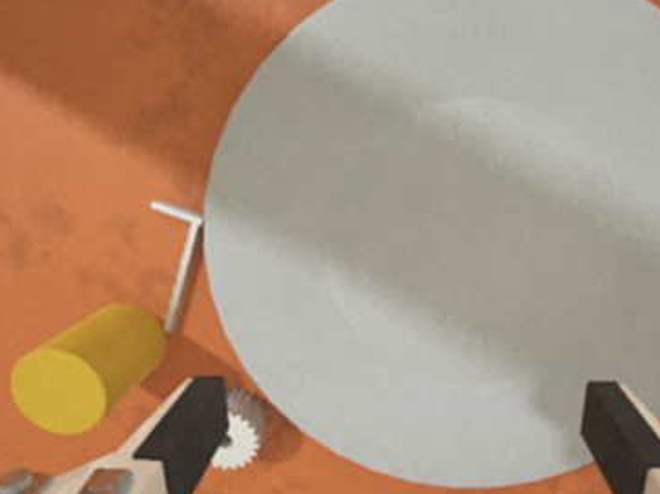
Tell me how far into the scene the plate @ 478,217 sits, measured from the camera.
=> 8 inches
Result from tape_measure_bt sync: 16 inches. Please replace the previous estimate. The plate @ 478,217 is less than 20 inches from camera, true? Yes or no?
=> yes
